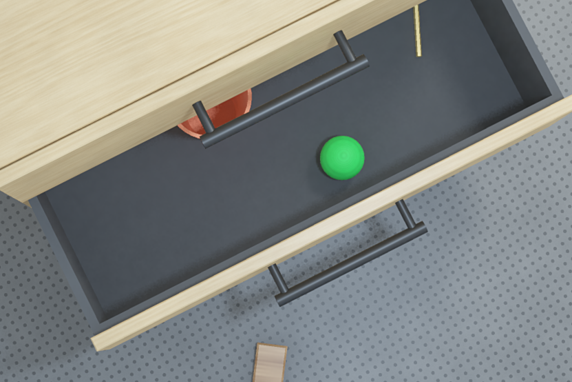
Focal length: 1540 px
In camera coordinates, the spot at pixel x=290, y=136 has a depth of 1406 mm.
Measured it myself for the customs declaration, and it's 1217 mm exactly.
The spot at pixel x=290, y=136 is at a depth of 1217 mm.
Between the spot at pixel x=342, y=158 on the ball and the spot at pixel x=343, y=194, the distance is 43 mm.
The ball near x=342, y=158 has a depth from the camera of 1182 mm.
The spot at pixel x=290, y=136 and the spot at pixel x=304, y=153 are 17 mm apart.
